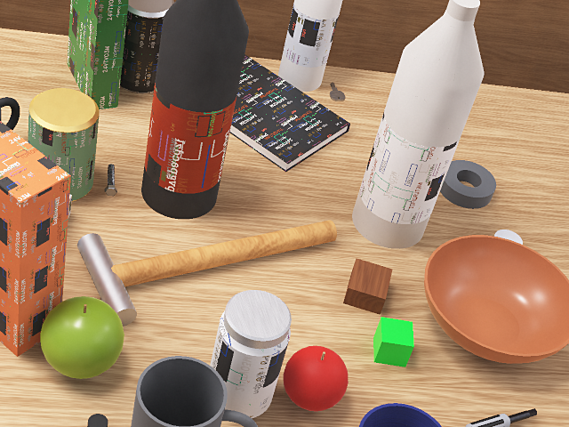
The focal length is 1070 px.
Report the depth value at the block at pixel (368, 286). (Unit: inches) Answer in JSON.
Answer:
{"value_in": 45.6}
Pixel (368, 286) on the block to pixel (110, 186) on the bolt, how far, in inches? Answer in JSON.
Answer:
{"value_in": 12.3}
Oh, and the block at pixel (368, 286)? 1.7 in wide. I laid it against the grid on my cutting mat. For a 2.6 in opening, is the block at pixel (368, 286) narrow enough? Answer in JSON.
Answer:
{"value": true}
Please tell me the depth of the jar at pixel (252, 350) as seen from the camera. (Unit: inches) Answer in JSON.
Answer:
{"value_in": 38.8}
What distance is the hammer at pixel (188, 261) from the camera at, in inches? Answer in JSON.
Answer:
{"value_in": 46}
